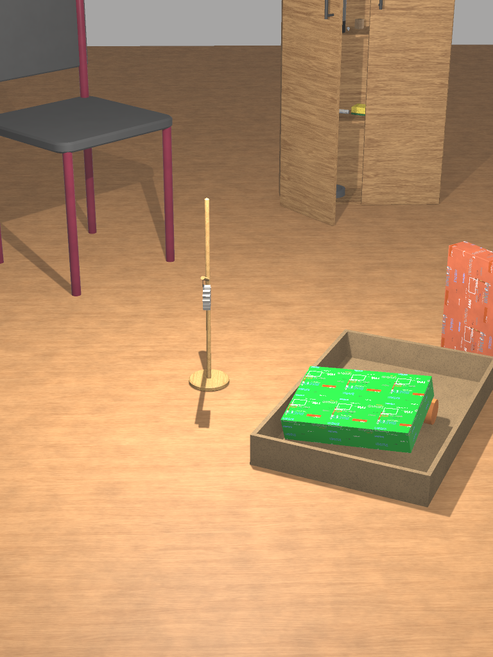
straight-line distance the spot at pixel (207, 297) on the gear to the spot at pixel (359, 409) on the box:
0.42 m.
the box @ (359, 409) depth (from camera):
2.52 m.
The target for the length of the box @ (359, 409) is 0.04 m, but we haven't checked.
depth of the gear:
2.52 m.
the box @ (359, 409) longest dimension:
0.3 m.
